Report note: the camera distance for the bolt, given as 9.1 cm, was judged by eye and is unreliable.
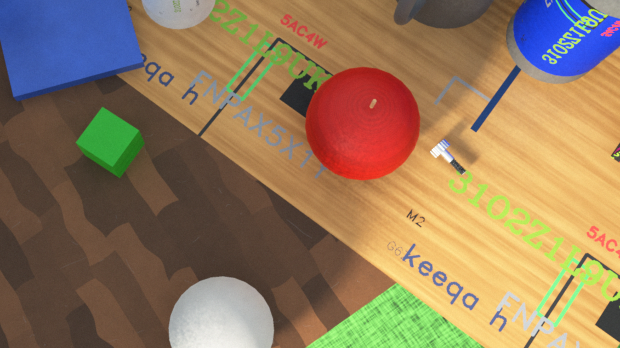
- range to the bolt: 50.8 cm
